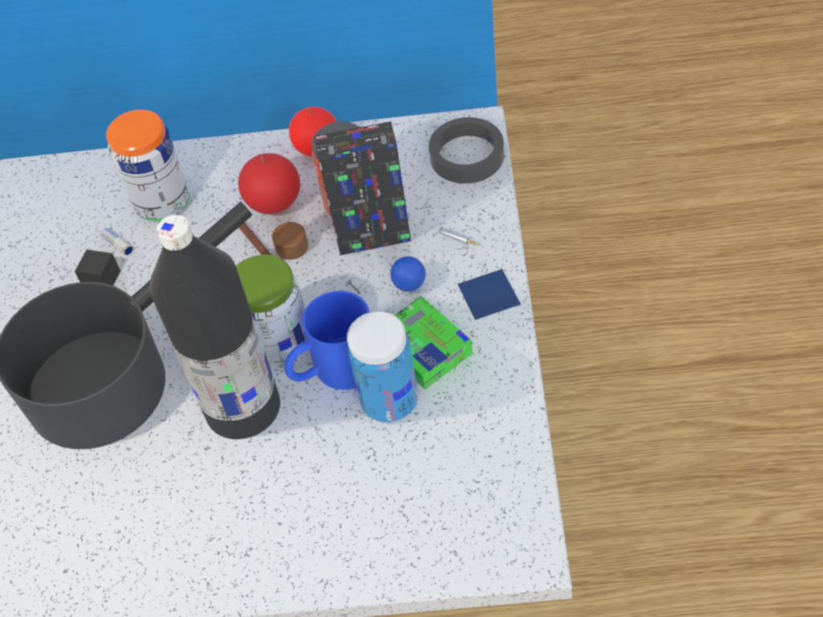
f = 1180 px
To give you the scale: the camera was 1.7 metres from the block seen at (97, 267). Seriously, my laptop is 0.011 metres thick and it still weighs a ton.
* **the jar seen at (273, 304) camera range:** 1.5 metres.
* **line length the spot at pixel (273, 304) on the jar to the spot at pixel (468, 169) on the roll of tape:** 0.4 metres.
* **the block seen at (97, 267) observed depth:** 1.7 metres.
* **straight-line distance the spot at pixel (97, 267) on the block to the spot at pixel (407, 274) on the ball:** 0.5 metres.
